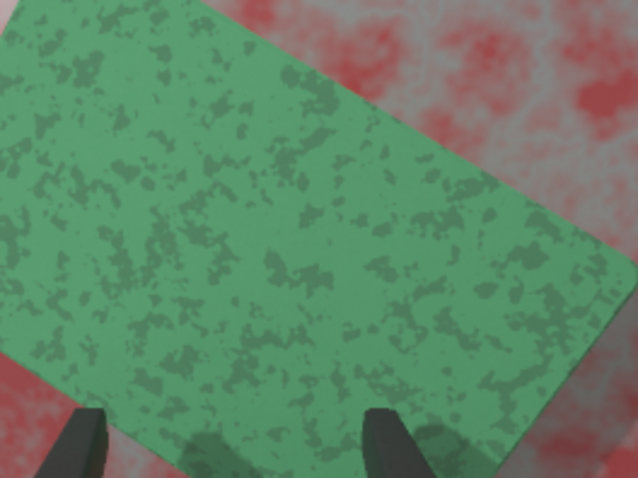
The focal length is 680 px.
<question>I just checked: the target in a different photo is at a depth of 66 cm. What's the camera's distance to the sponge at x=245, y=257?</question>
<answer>~11.8 cm</answer>
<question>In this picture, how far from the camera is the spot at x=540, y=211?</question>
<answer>~11.6 cm</answer>
